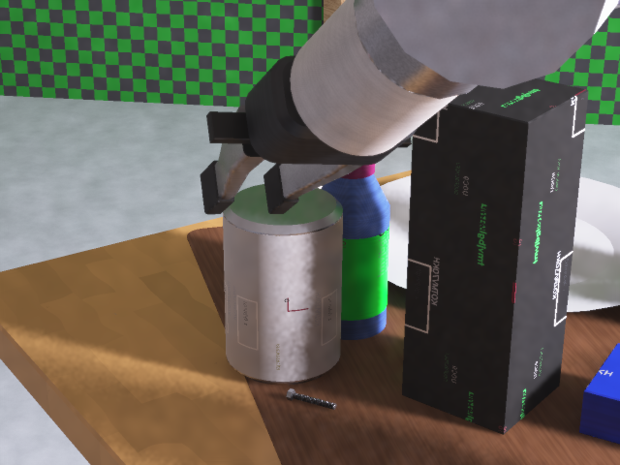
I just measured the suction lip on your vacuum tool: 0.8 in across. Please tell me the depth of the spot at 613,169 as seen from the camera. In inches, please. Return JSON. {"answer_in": 128.5}
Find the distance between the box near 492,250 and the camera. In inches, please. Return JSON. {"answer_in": 29.2}
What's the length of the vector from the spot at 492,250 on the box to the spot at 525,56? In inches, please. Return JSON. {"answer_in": 12}
